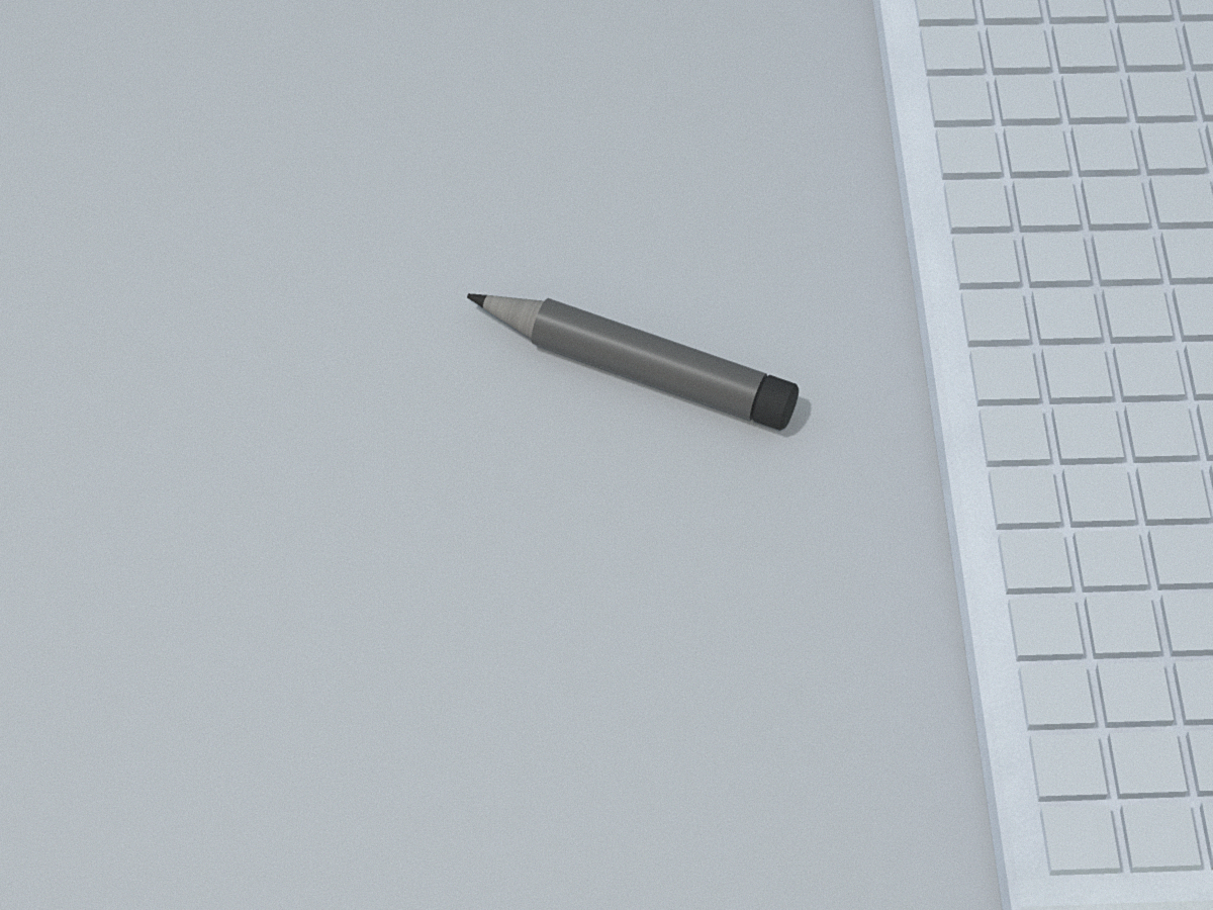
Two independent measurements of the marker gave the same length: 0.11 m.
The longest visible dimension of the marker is 0.11 m.
